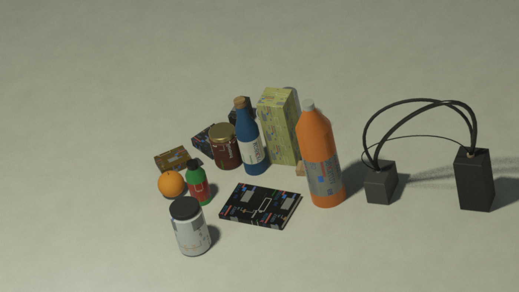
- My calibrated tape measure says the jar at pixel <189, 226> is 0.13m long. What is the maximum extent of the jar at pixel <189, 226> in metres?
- 0.13m.
